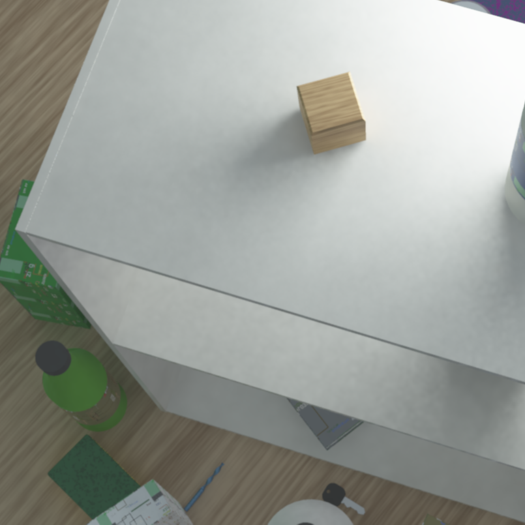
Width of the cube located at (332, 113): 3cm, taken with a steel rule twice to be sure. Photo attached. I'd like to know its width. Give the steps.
Real size = 3.0 cm (given)
So the width is 3.0 cm.
